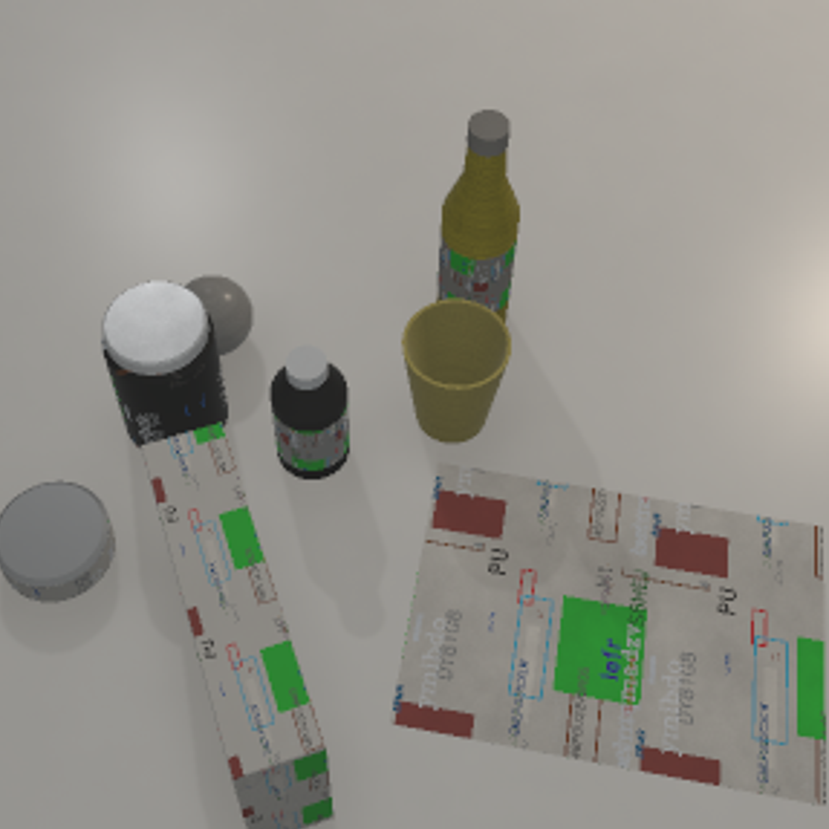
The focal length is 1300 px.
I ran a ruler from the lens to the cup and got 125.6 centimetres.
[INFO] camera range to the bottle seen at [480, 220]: 117 centimetres
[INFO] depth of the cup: 125.6 centimetres
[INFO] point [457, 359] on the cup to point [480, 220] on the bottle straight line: 15.5 centimetres
